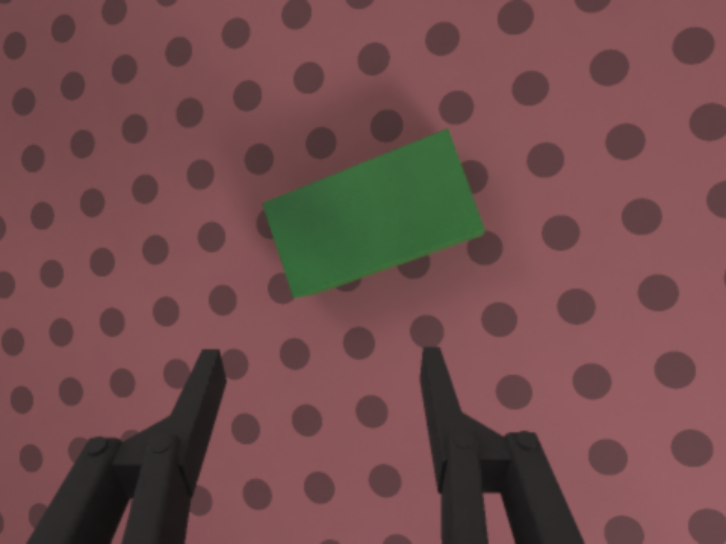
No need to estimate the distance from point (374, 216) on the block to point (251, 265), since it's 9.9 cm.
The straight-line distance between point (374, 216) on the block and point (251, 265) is 9.9 cm.
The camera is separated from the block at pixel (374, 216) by 25.9 cm.
